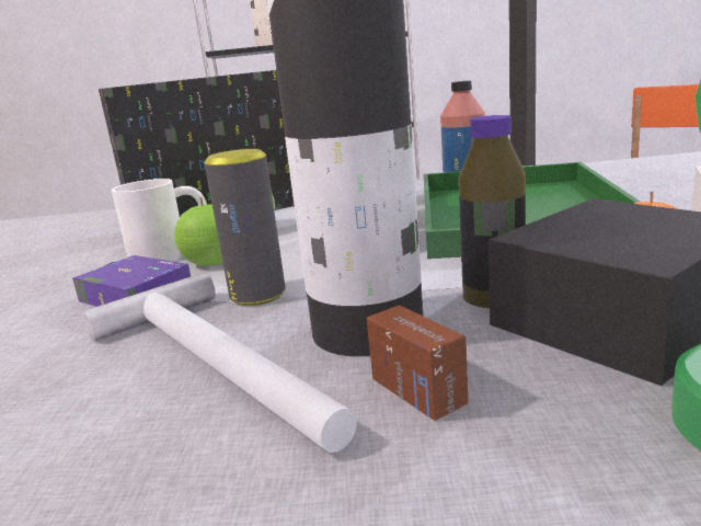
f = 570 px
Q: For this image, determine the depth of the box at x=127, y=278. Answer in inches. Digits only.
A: 21.4
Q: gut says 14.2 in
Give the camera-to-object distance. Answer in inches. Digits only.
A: 21.4
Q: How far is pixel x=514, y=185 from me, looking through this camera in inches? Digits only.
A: 17
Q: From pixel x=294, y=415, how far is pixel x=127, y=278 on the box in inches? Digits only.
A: 11.7
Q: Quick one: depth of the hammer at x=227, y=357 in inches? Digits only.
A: 15
